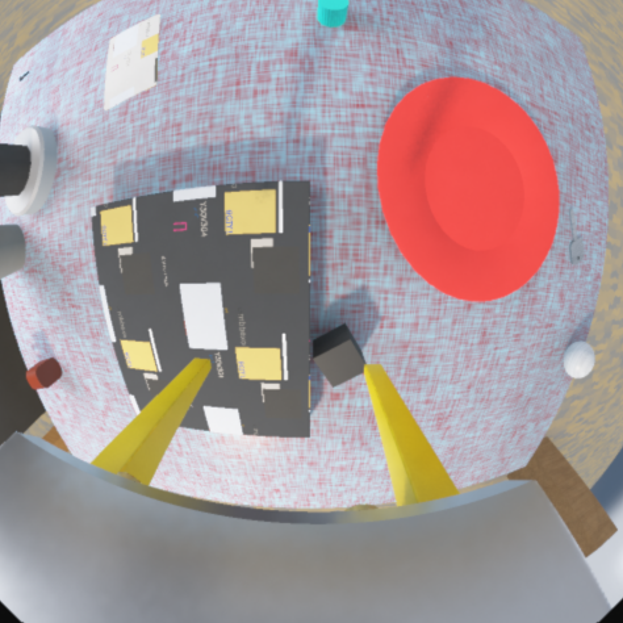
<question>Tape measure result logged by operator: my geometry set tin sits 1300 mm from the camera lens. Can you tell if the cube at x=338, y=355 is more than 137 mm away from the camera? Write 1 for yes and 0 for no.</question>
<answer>1</answer>
